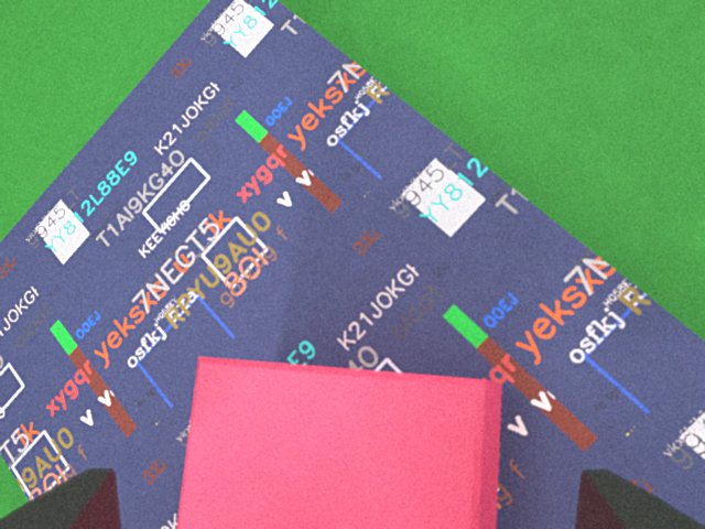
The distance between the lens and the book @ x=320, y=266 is 6.3 inches.
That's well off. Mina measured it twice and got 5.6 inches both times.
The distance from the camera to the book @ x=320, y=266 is 5.6 inches.
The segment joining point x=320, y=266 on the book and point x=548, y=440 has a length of 2.4 inches.
